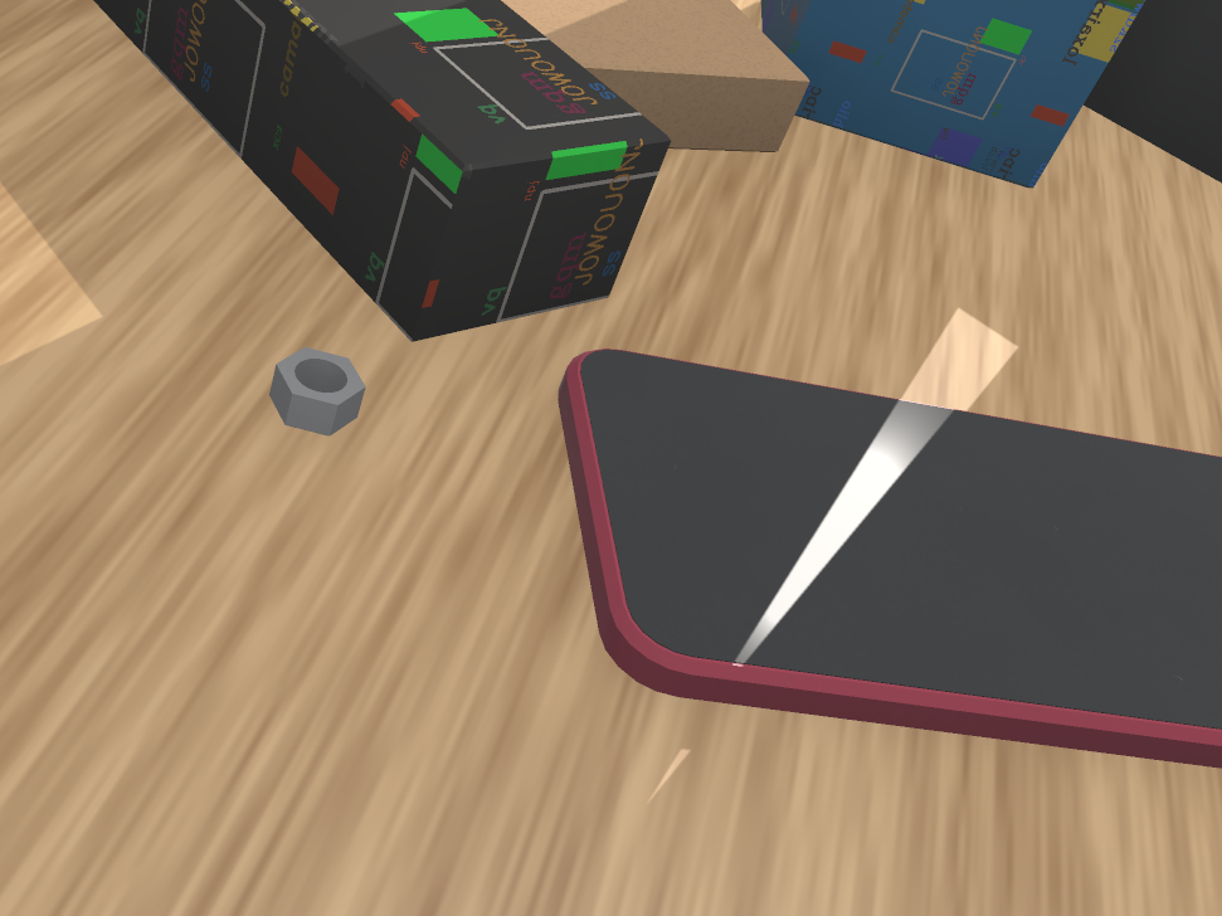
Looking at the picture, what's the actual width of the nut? Roughly 14 millimeters.
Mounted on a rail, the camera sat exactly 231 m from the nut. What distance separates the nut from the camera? That 231 m doesn't fit this picture. I'd estimate 231 millimeters.
